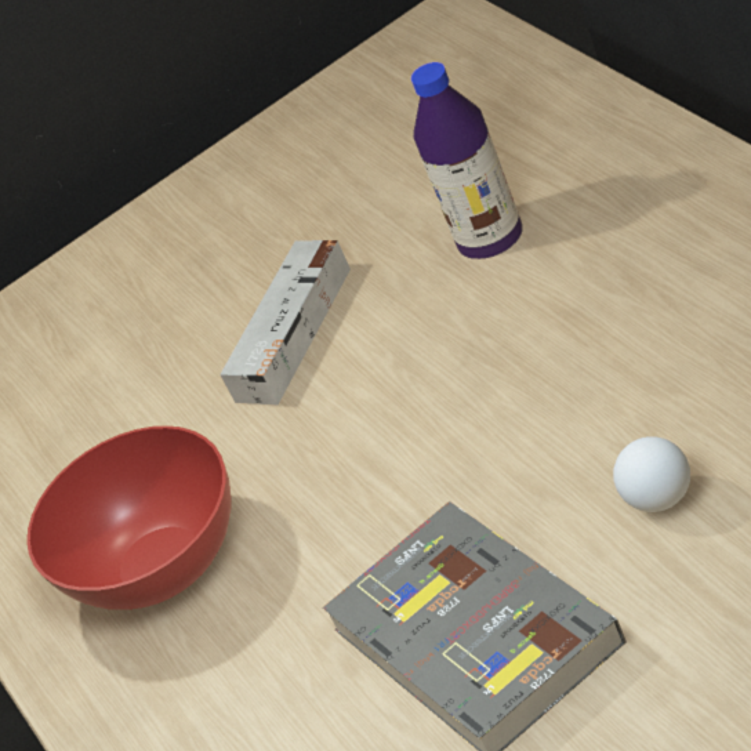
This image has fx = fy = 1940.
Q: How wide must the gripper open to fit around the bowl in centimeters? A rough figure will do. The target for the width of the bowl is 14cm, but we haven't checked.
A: 18cm.
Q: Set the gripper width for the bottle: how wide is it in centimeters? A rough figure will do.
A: 6cm.
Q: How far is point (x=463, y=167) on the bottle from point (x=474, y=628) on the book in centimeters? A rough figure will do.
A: 46cm.
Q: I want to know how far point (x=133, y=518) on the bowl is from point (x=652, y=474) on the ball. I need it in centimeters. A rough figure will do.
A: 47cm.
